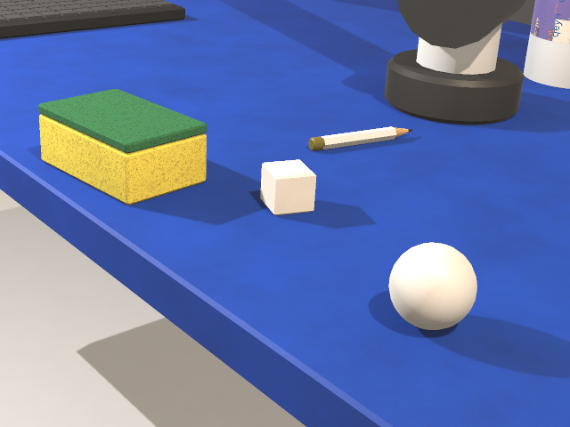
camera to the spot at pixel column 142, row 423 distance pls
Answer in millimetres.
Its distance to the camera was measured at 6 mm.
That 6 mm doesn't fit this picture. I'd estimate 1587 mm.

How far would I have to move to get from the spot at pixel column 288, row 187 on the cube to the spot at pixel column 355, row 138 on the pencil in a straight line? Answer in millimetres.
135 mm

